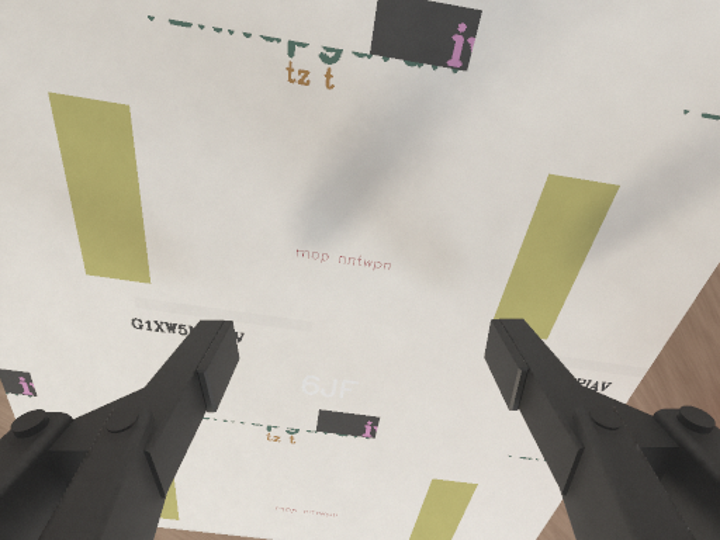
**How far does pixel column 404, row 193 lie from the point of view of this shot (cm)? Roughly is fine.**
~9cm

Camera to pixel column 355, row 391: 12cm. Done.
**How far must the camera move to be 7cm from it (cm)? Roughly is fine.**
5cm

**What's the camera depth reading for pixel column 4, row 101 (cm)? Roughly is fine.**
~8cm

